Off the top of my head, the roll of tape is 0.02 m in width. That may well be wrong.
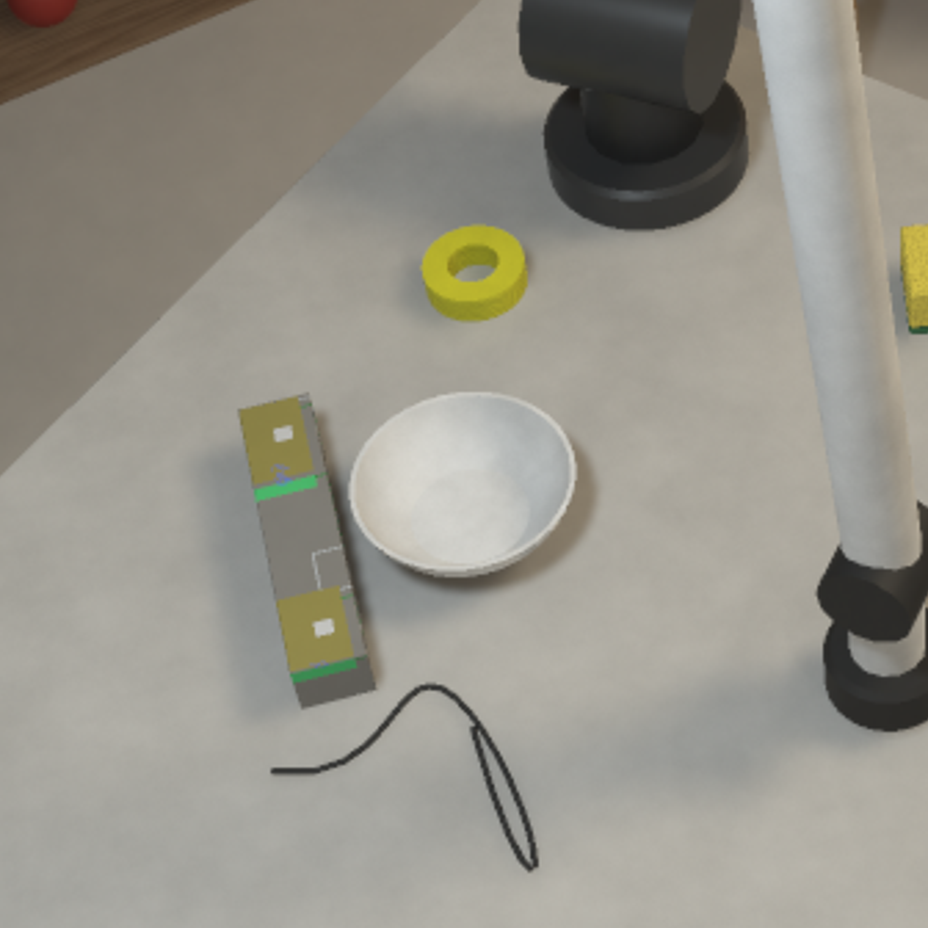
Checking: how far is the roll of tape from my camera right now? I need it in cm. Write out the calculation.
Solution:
Real size ≈ 6.3 cm
Endpoints: (423, 274), (526, 274)
Apparent size = 526 - 423 = 103 px
Focal length ≈ 2770 px
Depth = focal length · real size / apparent size = 2770 · 6.3 / 103 = 169.4 cm
